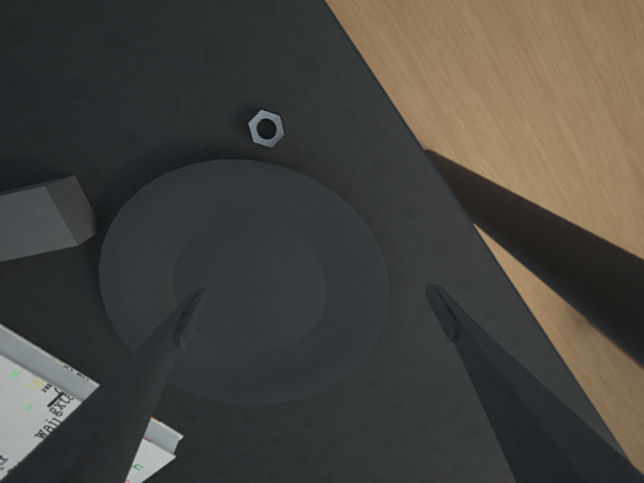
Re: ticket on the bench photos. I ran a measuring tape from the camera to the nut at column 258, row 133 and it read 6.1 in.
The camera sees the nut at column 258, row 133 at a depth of 6.1 in.
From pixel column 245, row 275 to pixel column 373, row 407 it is 5.3 in.
